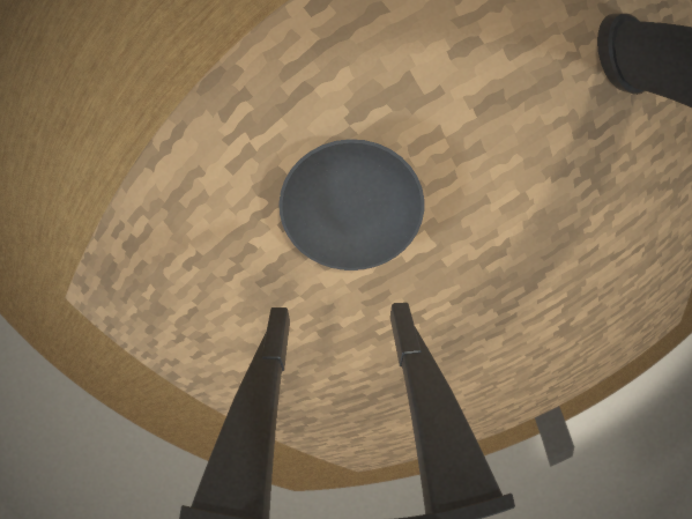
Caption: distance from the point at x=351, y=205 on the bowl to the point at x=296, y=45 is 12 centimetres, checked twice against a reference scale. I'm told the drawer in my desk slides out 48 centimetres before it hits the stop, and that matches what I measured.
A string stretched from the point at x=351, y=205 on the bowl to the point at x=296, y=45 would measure 12 centimetres.
